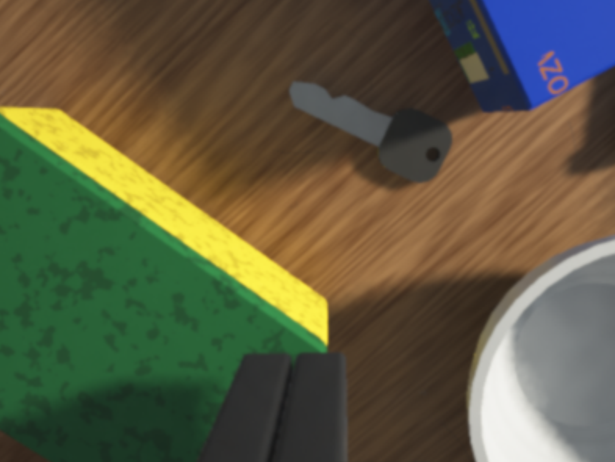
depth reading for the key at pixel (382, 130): 0.16 m
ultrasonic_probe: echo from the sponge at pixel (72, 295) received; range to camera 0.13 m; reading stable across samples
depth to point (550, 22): 0.12 m
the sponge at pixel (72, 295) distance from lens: 0.13 m
